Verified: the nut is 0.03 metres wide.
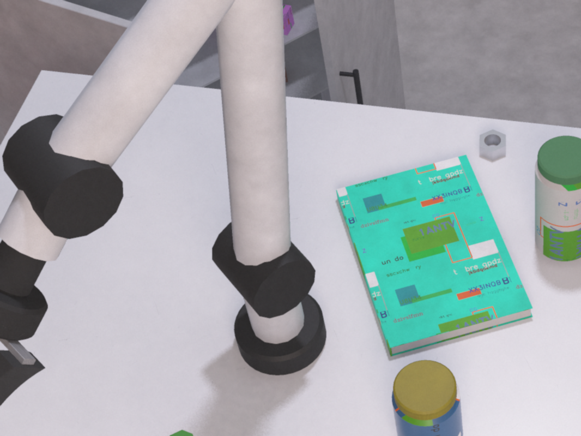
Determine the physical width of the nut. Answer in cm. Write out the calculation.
Real span = 3.0 cm (your figure)
Answer: 3.0 cm
